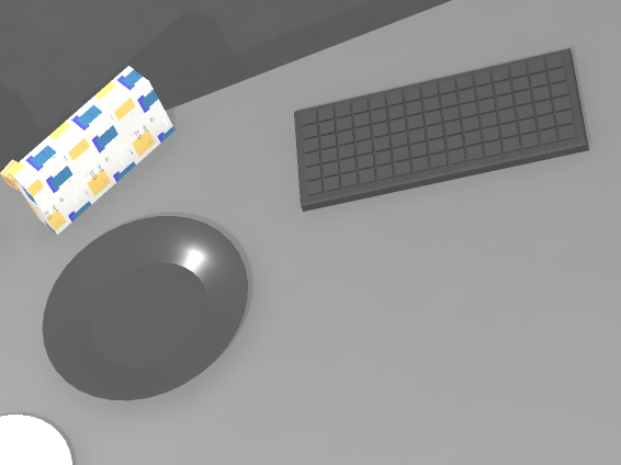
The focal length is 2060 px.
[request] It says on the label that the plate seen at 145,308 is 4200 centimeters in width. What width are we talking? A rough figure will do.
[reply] About 23 centimeters, going by the photo. Is 4200 centimeters a typo?
